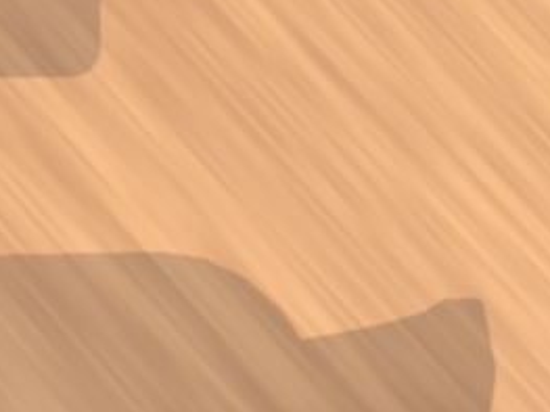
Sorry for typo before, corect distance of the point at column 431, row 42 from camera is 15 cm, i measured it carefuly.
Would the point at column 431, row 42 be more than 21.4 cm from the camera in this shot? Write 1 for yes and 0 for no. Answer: 0
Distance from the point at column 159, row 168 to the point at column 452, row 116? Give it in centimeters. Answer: It comes to 5.4 cm.
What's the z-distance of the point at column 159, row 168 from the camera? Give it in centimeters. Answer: 14.3 cm from the camera.
